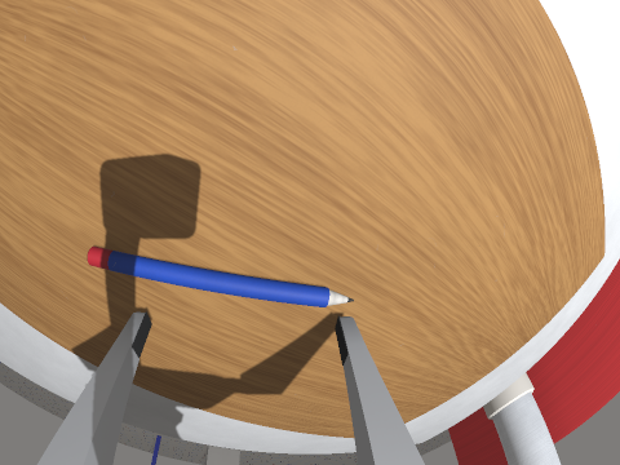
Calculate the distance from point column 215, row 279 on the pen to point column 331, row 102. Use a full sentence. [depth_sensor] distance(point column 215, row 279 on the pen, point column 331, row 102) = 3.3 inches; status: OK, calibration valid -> The direct distance between point column 215, row 279 on the pen and point column 331, row 102 works out to 3.3 inches.
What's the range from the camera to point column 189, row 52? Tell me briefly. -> The depth of point column 189, row 52 is 2.7 inches.
